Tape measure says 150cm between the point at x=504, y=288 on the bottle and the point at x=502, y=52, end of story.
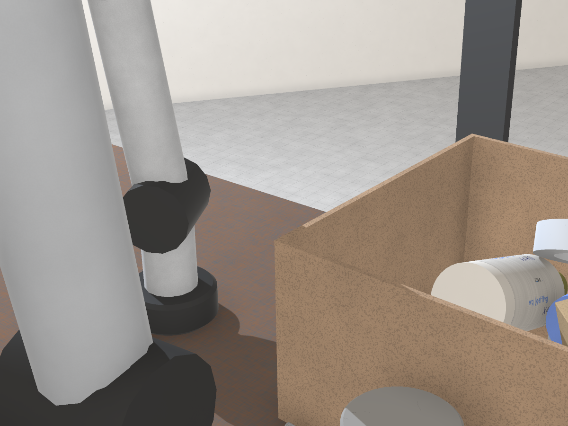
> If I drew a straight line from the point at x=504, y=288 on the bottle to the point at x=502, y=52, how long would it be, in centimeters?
150cm
